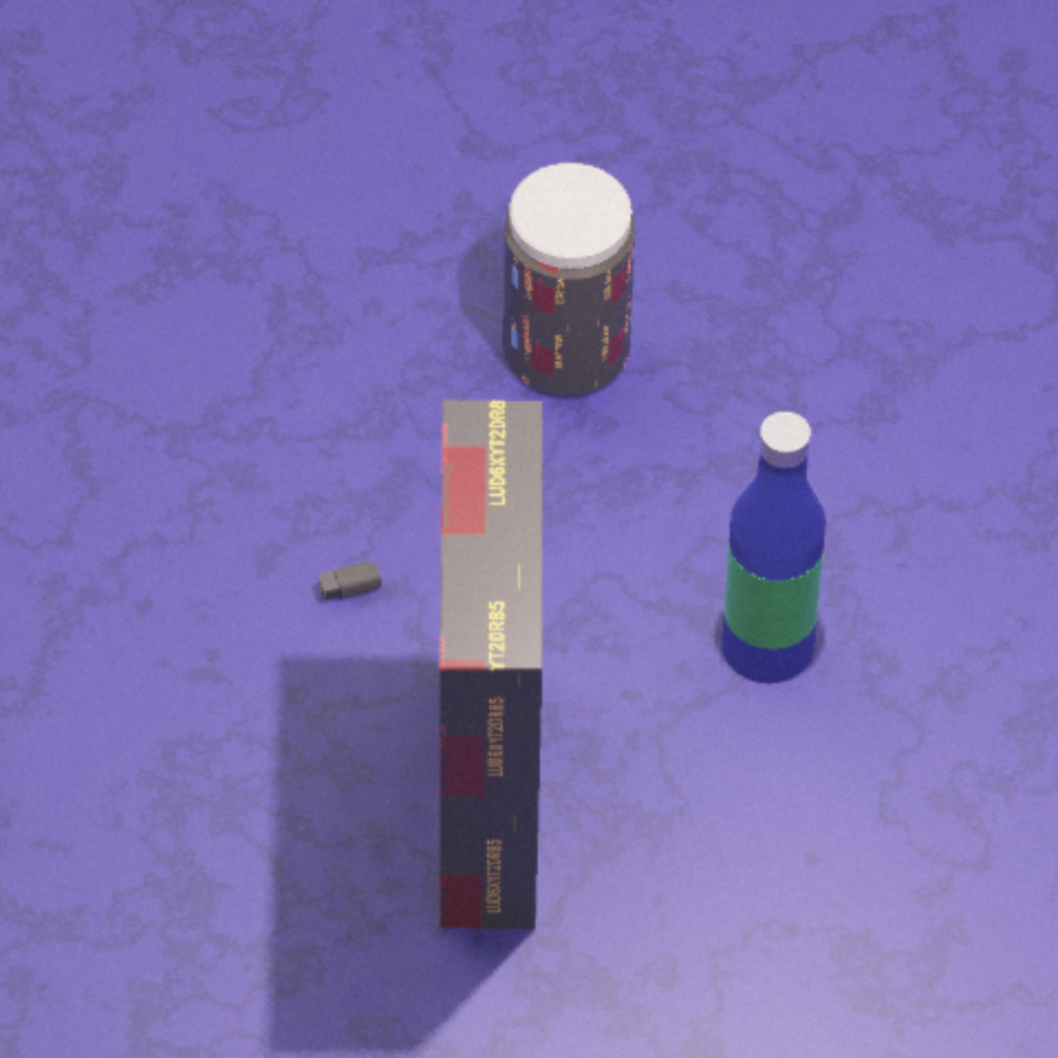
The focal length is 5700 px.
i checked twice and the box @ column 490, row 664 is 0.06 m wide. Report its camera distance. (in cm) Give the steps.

Physical size: about 6.0 cm, as given
Edges: (439, 664), (541, 664)
Size in the image = 541 - 439 = 102 px
Distance from the camera = focal length * physical size / size in the image = 5700 * 6.0 / 102 = 335.3 cm
